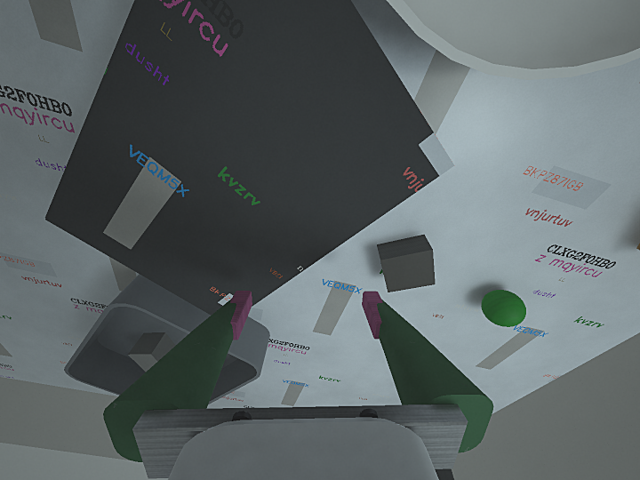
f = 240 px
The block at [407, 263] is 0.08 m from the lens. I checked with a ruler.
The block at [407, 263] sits 0.08 m from the camera.
